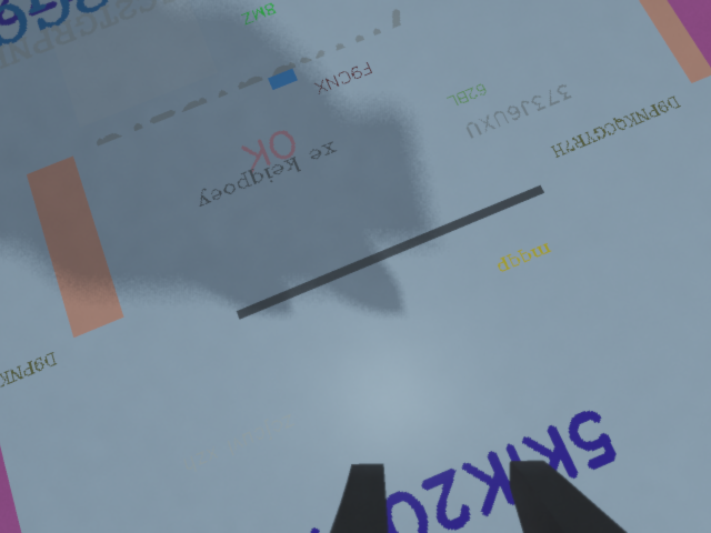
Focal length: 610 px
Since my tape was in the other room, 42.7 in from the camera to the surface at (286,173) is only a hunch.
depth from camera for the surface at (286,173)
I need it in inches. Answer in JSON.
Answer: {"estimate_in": 6.6}
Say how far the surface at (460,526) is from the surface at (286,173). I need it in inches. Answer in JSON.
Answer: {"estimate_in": 3.9}
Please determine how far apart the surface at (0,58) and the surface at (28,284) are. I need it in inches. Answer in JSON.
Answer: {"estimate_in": 2.8}
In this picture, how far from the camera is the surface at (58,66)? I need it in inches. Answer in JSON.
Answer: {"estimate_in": 7.1}
